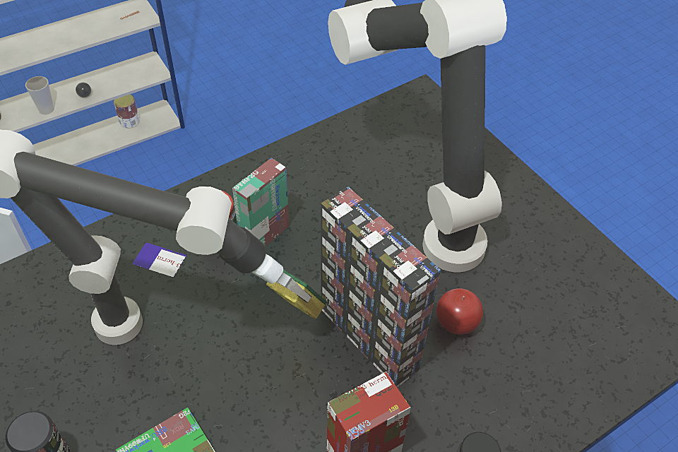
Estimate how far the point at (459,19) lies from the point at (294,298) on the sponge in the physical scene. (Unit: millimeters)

That's roughly 482 millimeters.

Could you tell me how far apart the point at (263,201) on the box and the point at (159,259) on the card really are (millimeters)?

Just about 238 millimeters.

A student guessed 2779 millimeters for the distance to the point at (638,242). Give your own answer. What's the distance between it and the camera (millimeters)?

Roughly 2537 millimeters.

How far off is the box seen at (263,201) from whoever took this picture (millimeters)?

The camera is 1357 millimeters from the box seen at (263,201).

